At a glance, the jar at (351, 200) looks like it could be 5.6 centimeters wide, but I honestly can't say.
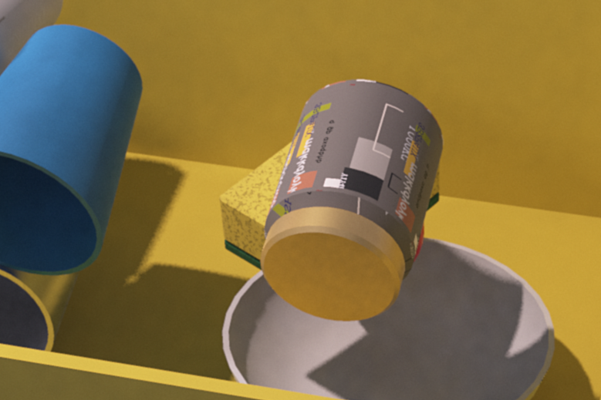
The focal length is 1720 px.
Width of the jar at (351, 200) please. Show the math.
Distance from the camera ~ 76.3 cm
Endpoints: (279, 181), (424, 219)
Apparent size = sqrt((424 - 279)**2 + (219 - 181)**2) = 150 px
Physical size = distance from the camera * apparent size / focal length = 76.3 * 150 / 1720 = 6.7 cm
